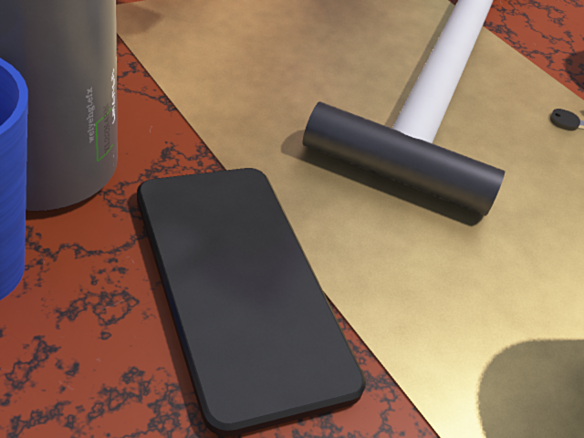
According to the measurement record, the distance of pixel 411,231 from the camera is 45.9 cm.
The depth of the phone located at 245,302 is 38.2 cm.
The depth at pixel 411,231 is 45.9 cm.
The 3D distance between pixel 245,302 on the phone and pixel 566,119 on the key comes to 34.5 cm.
